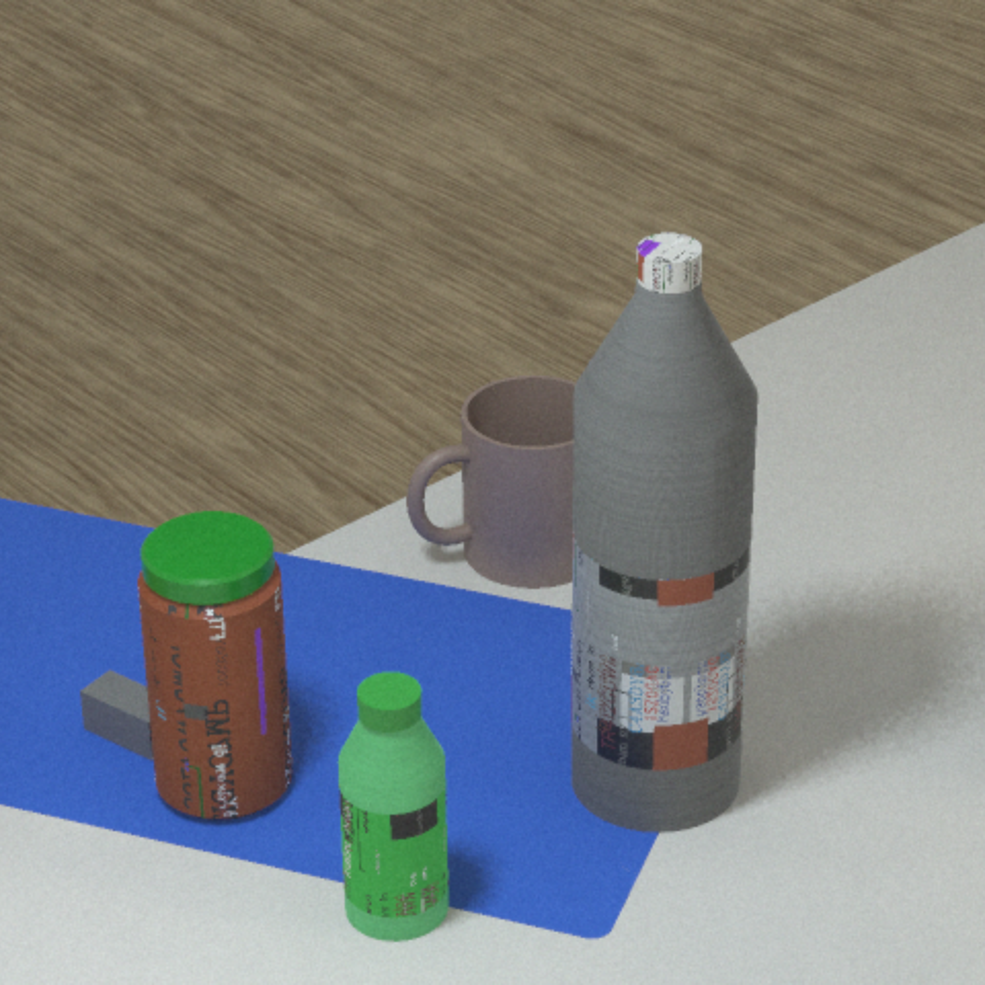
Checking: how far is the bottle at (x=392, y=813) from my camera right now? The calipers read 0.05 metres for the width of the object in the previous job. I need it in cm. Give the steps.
Actual size ≈ 4.9 cm
Endpoints: (342, 808), (446, 804)
Size in the image = √((446 - 342)² + (808 - 804)²) = 104 px
Focal length ≈ 2900 px
Depth = focal length × actual size / size in the image = 2900 × 4.9 / 104 = 136.6 cm
